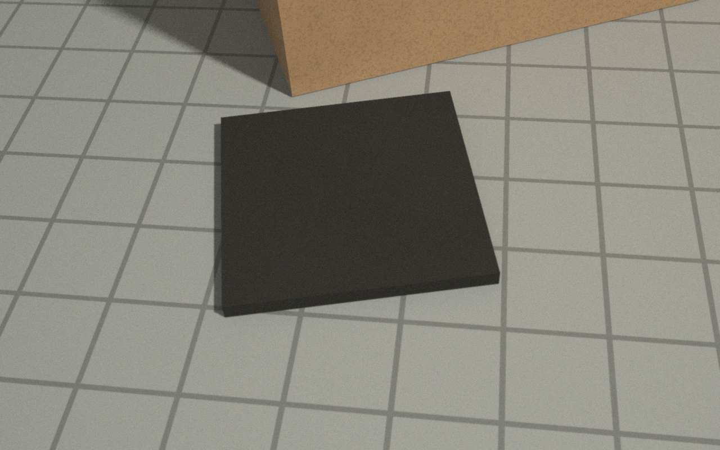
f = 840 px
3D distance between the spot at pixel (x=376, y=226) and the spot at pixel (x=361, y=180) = 1.1 inches.
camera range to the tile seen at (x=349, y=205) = 13.6 inches.
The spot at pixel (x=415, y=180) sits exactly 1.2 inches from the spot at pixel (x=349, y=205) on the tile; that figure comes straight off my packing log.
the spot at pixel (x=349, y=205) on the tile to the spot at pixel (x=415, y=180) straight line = 1.2 inches.
